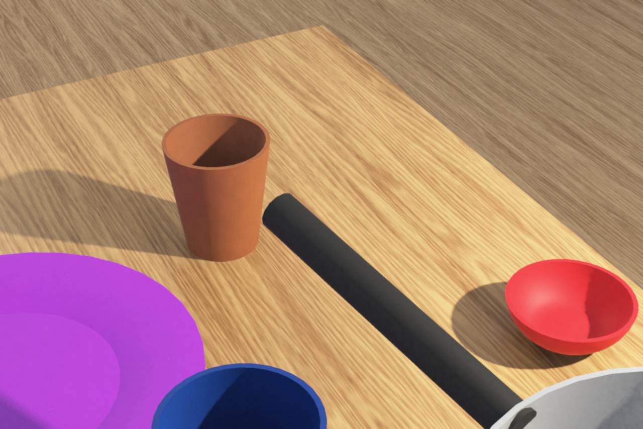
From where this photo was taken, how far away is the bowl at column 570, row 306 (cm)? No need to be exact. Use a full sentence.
The depth at the bowl at column 570, row 306 is 73 cm.

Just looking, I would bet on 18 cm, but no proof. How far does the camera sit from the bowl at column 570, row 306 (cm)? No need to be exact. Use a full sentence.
The depth at the bowl at column 570, row 306 is 73 cm.

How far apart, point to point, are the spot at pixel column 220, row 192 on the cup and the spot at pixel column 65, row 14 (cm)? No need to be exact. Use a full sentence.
The direct distance between the spot at pixel column 220, row 192 on the cup and the spot at pixel column 65, row 14 works out to 206 cm.

